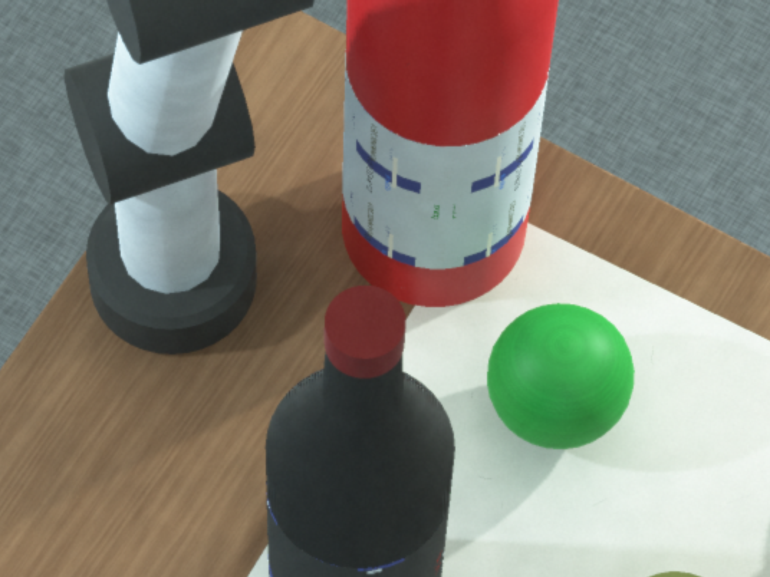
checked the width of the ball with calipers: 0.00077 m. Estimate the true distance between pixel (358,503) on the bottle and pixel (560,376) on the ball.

0.21 m.

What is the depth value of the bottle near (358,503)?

1.25 m.

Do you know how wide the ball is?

0.00077 m can't be right. It looks like about 0.07 m.

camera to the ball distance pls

1.42 m.

